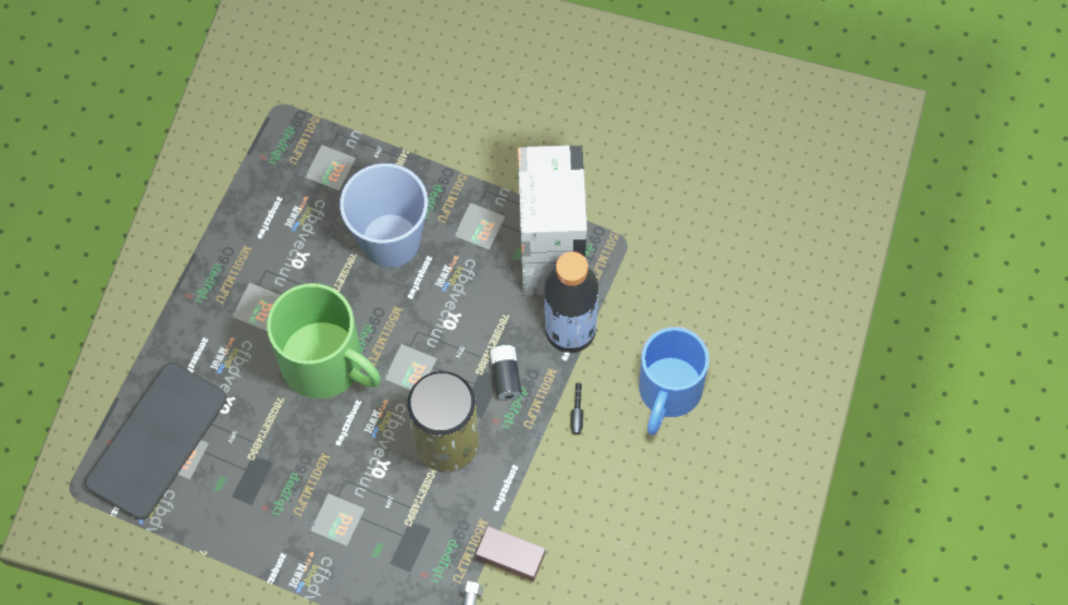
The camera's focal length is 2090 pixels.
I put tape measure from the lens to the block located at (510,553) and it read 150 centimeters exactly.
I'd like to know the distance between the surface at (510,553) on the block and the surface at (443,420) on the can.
12 centimeters.
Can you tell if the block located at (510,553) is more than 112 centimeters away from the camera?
Yes.
